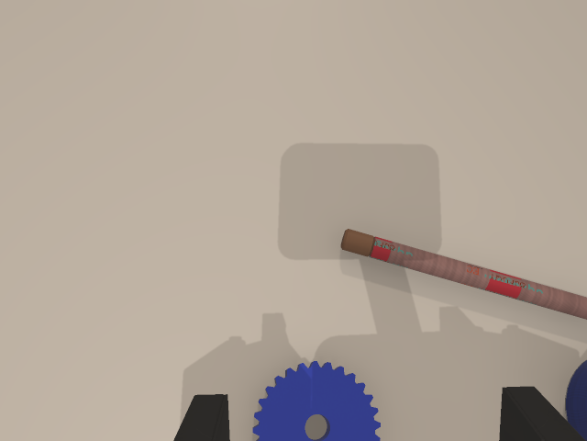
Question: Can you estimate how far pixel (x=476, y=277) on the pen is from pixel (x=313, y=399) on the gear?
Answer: around 0.09 meters

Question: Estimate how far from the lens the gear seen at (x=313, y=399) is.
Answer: around 0.22 meters

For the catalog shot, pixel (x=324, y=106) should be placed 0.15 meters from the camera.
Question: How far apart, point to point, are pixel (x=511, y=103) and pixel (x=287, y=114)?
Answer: around 0.12 meters

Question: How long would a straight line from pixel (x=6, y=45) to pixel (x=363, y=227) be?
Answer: around 0.2 meters

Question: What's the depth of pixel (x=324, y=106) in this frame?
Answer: around 0.27 meters

